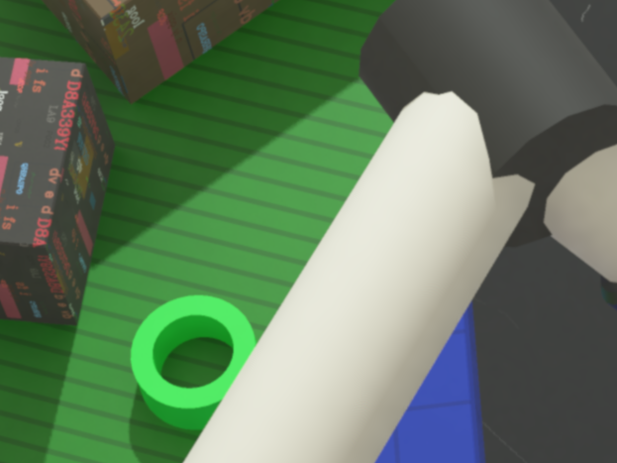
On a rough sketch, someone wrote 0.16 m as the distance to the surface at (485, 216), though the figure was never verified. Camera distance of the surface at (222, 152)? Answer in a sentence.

Its depth is about 2.01 m.

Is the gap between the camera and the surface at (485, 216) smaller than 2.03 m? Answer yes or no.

Yes.

